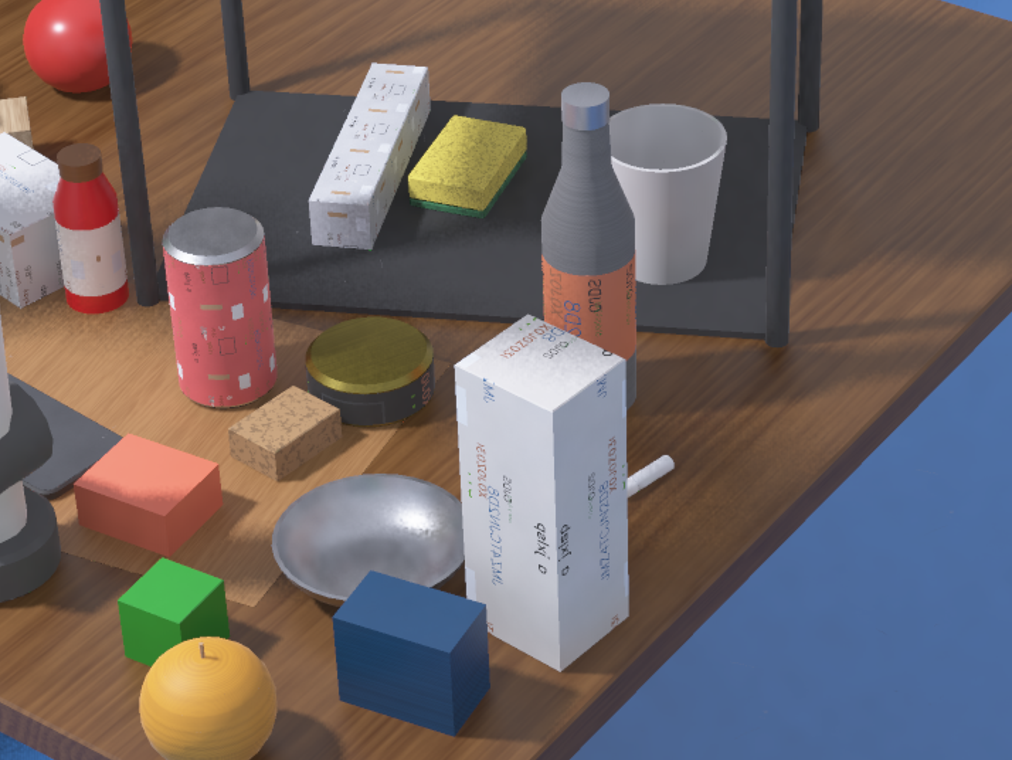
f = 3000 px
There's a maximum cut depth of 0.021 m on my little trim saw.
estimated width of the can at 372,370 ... 0.08 m
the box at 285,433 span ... 0.07 m
